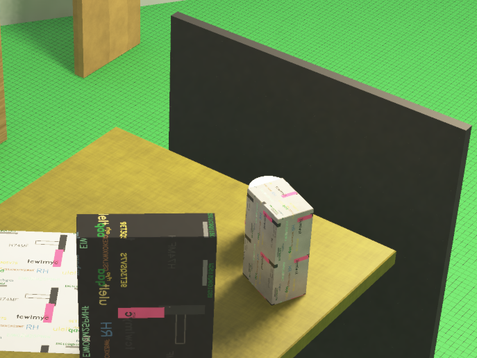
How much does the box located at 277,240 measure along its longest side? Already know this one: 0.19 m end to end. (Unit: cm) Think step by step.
Physical size = 19.0 cm (from the question)
Answer: 19.0 cm
